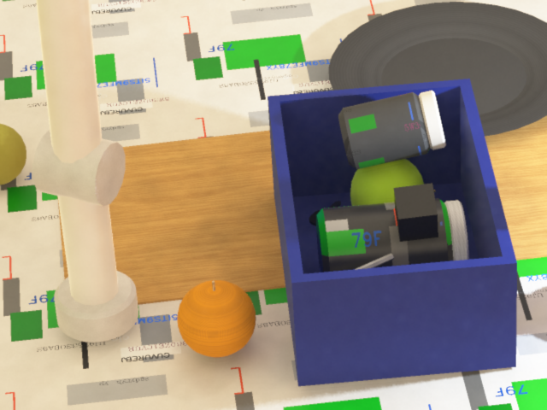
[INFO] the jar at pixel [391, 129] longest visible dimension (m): 0.09
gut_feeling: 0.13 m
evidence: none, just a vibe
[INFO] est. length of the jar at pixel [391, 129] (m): 0.09
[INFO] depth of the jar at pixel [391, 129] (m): 2.27
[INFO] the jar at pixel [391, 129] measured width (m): 0.06
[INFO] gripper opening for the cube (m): 0.04
